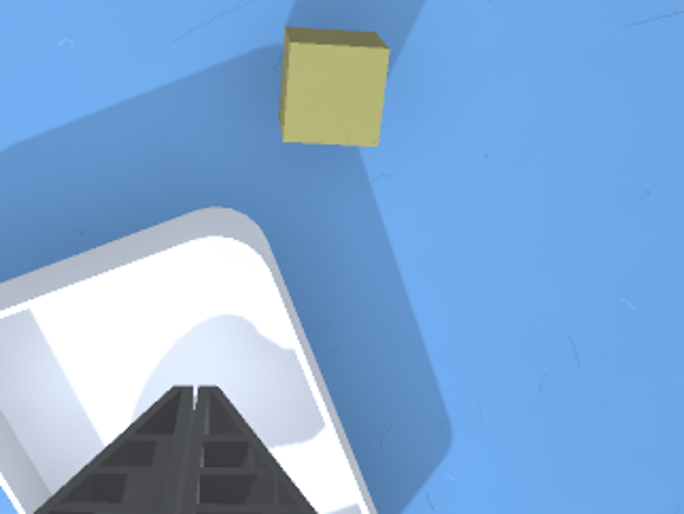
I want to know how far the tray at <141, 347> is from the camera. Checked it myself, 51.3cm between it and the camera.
51.3cm.
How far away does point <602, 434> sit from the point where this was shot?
Roughly 57.3cm.
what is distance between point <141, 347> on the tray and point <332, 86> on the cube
Roughly 18.6cm.
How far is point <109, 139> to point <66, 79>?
Roughly 3.5cm.
